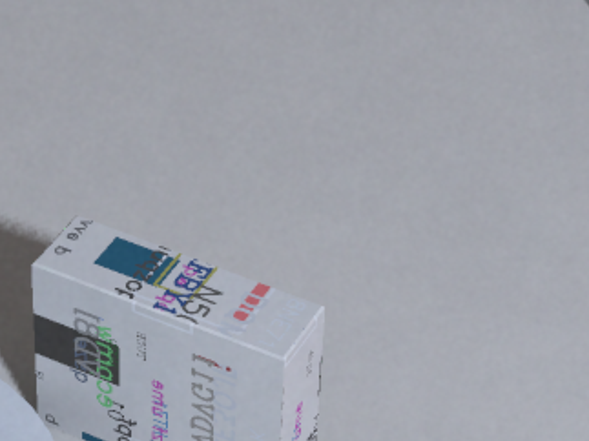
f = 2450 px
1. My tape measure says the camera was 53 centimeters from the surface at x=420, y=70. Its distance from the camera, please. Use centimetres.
53 centimeters.
